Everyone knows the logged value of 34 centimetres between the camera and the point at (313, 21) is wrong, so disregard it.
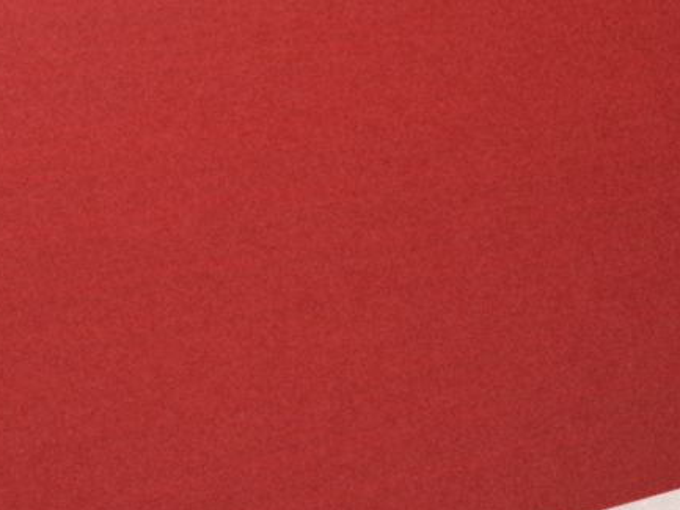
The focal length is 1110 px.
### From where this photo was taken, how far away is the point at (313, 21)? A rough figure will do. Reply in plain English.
Measured from the camera, the point at (313, 21) is 28 centimetres away.

